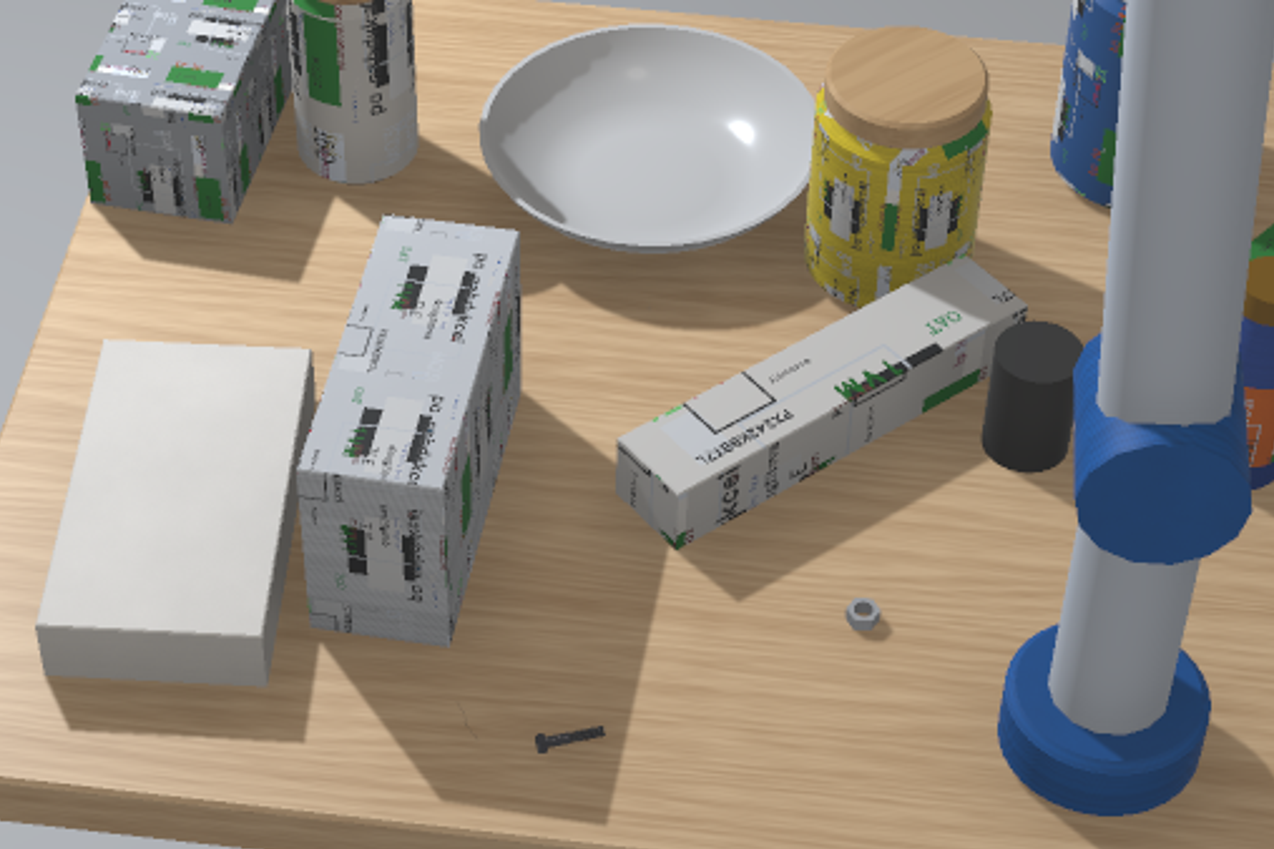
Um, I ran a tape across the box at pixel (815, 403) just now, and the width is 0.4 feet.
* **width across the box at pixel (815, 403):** 0.4 feet
